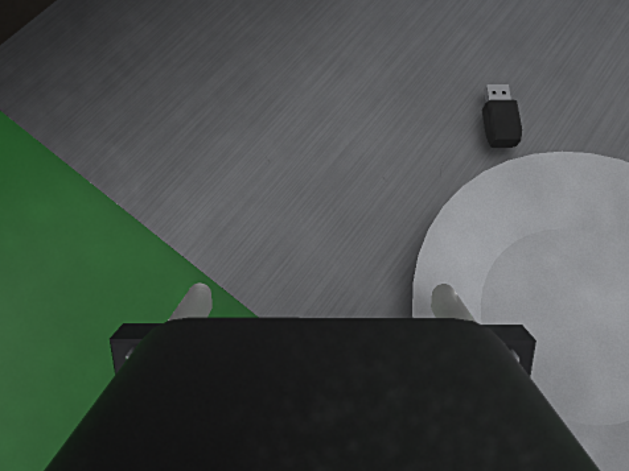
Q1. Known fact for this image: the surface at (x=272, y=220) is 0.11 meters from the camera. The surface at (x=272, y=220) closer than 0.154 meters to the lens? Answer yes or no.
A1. yes

